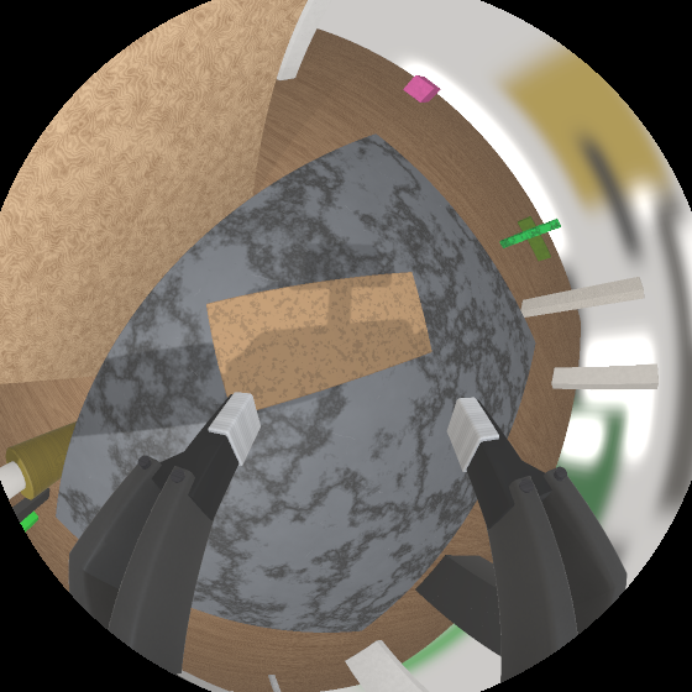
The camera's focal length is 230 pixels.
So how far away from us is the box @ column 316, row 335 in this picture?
170 millimetres

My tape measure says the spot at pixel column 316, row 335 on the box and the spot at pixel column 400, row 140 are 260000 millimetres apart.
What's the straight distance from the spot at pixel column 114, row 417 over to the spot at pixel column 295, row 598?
397 millimetres

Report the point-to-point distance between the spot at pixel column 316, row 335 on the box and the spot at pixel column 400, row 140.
That 260000 millimetres doesn't fit this picture. I'd estimate 1979 millimetres.

